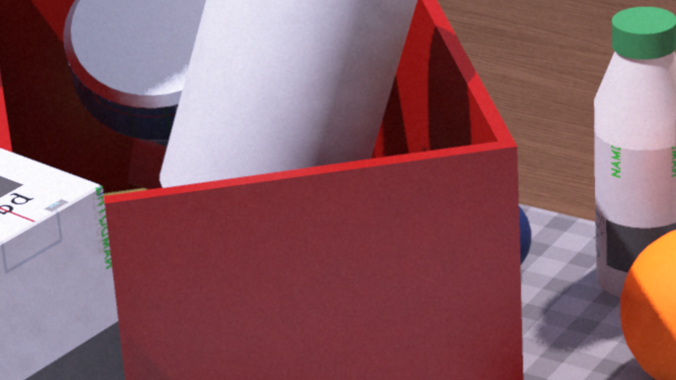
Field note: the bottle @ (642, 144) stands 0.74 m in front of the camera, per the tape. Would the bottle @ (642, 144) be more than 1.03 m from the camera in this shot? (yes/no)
No.
